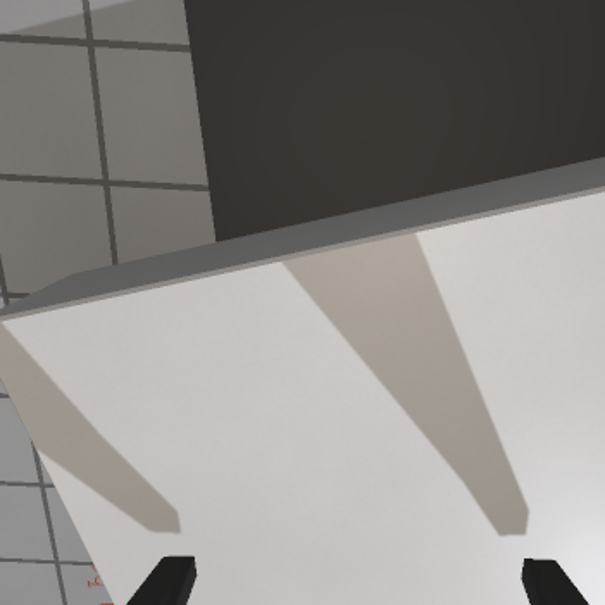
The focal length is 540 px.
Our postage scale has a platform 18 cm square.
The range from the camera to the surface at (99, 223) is 14 cm.
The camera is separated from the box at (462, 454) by 10.3 cm.
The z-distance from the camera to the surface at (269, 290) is 9.7 cm.
